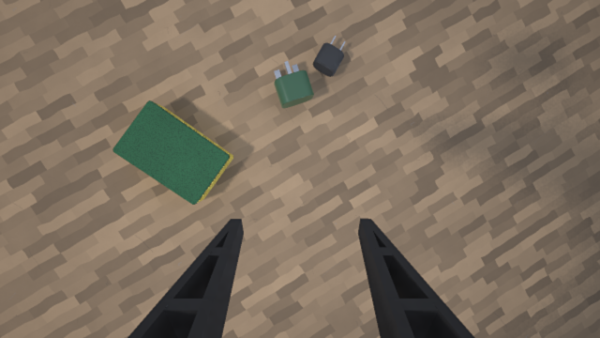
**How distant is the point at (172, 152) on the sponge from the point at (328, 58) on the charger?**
19.8cm

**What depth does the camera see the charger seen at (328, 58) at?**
29.3cm

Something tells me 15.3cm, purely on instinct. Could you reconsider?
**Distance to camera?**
29.3cm

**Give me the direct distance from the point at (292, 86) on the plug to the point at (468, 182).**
25.8cm

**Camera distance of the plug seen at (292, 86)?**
28.1cm

